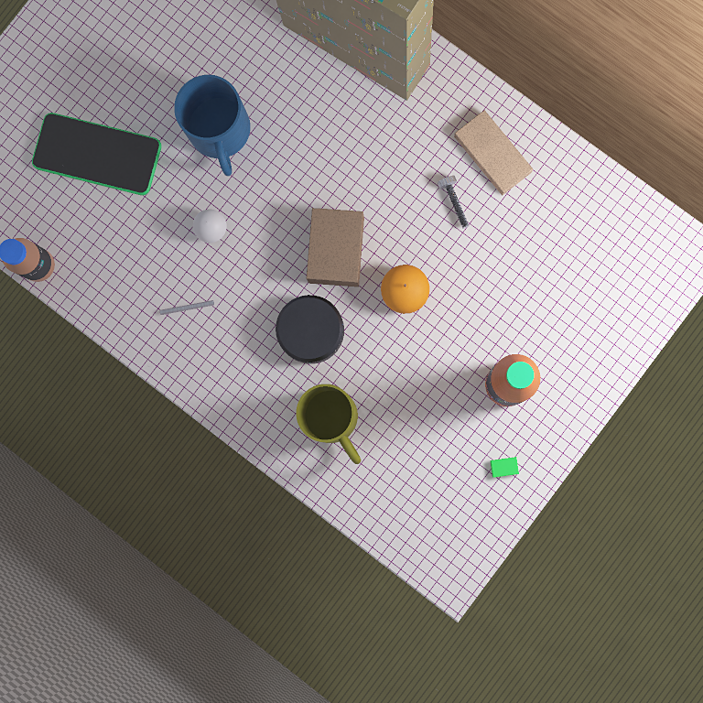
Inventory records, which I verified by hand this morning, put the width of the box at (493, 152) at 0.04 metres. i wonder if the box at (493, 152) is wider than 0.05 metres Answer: Nope.
